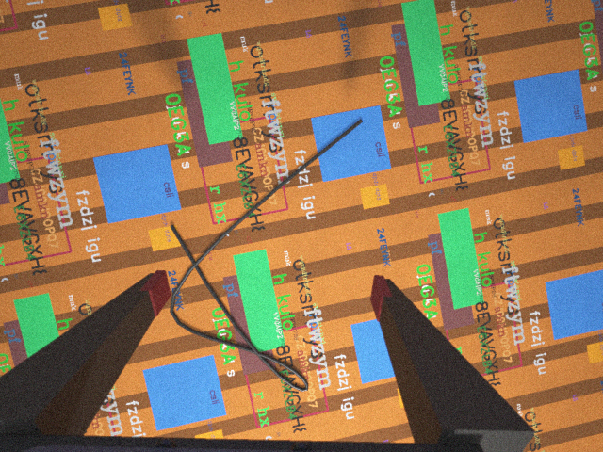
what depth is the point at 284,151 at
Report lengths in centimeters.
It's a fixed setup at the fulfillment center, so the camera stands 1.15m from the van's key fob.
25.7

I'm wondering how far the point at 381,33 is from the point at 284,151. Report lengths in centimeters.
14

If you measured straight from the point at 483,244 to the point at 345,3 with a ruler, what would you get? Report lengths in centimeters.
25.9

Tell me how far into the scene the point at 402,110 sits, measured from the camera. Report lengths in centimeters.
26.2

